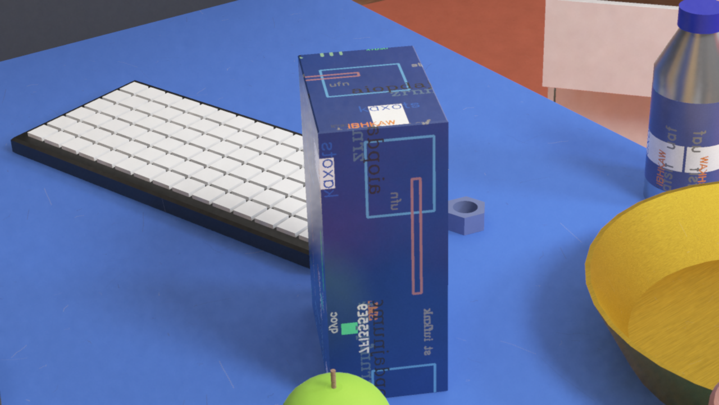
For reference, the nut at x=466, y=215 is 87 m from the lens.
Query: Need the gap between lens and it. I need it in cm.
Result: It looks closer to 87 centimeters, so I'd double-check that 87 m.
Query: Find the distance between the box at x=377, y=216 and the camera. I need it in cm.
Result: 66.8 centimeters
